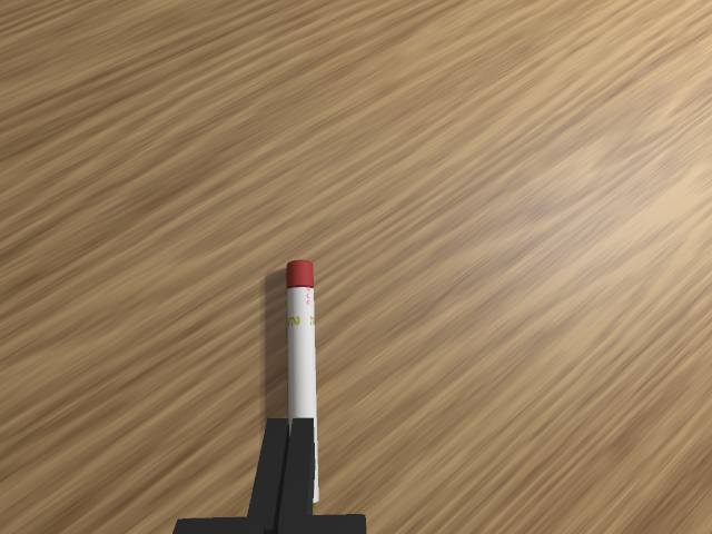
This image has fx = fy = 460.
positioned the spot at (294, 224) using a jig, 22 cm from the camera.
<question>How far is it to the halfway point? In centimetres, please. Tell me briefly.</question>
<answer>Going by the figure you gave, it's 11 cm.</answer>
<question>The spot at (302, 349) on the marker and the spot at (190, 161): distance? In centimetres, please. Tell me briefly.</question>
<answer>I get 10 cm.</answer>
